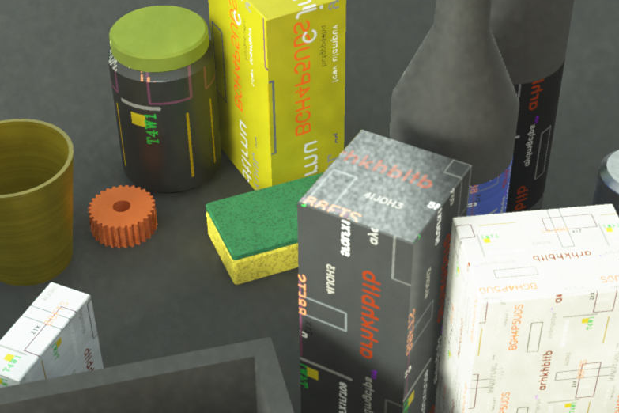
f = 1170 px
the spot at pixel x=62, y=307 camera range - 28 in.
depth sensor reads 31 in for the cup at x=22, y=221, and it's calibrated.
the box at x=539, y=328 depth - 23 in.
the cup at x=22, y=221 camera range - 31 in.
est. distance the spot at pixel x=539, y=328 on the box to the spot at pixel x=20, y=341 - 12 in.
